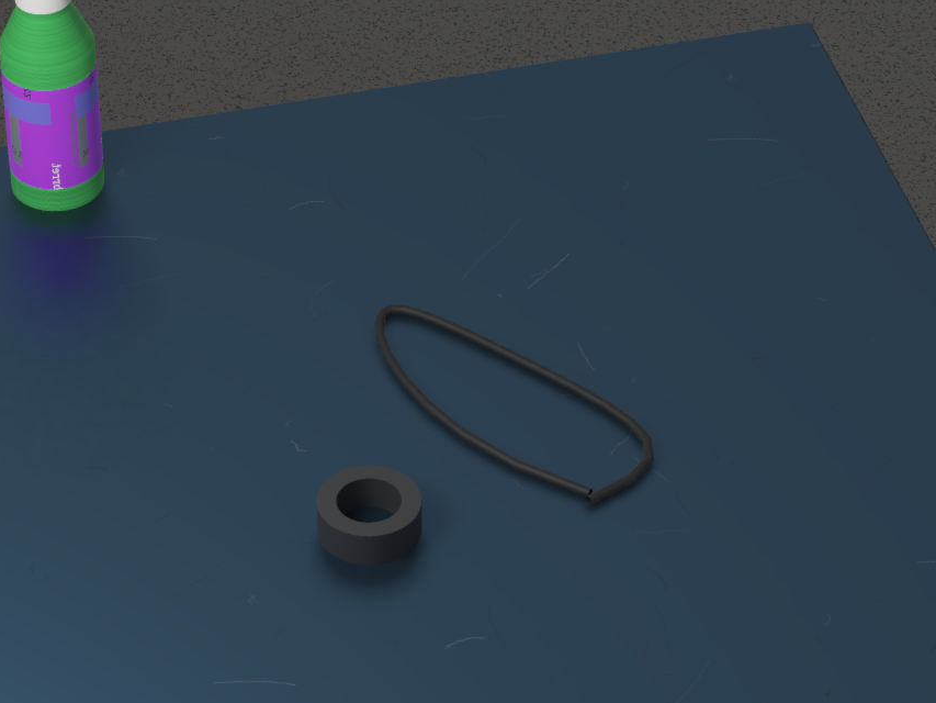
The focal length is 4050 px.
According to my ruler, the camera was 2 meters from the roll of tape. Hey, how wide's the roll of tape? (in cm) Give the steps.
Depth ≈ 200.0 cm (your figure)
Opposite edges: (317, 515), (420, 515)
Size in pixels = 420 − 317 = 103 px
True size = depth × size in pixels ÷ focal length = 200.0 × 103 ÷ 4050 = 5.1 cm
